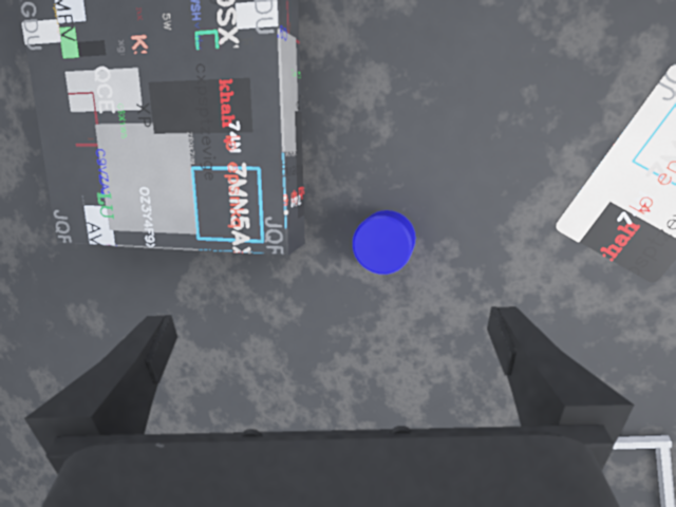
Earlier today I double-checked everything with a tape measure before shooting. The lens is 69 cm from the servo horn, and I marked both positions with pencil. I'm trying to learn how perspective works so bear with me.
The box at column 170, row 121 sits 23.9 cm from the camera.
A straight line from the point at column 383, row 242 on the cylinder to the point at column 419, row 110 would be 6.9 cm long.
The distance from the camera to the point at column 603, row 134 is 21.7 cm.
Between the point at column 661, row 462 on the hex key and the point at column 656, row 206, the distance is 13.2 cm.
